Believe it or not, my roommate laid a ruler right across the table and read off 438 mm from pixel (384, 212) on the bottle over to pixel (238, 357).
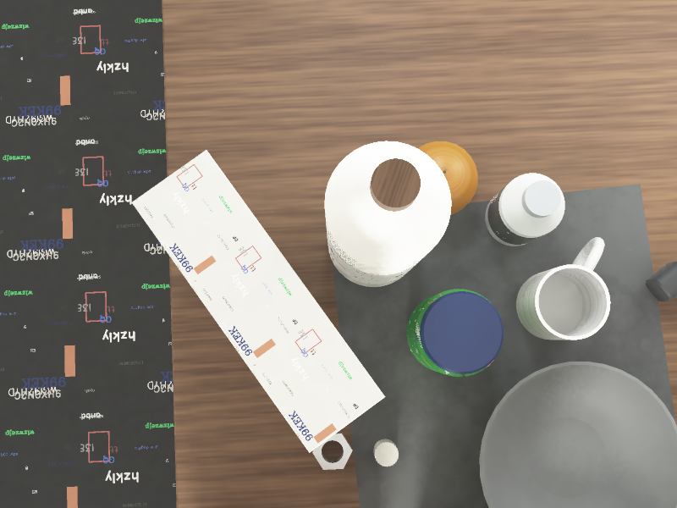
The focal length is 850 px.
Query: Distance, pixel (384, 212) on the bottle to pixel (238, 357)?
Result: 438 mm
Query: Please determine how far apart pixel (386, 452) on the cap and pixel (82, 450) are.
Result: 1497 mm
